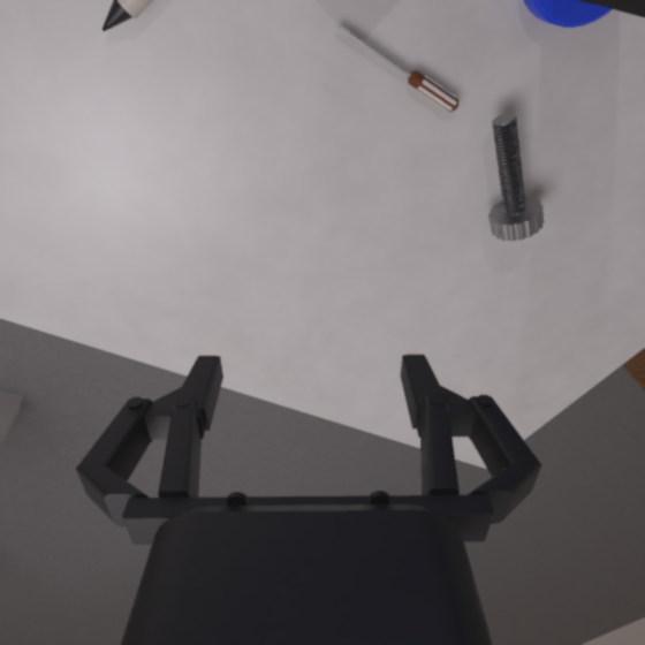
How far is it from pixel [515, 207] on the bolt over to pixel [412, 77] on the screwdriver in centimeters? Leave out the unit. 15.1
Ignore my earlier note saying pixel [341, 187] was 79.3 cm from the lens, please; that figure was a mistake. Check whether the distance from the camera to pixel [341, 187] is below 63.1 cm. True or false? True.
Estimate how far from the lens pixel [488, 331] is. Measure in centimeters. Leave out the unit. 57.1
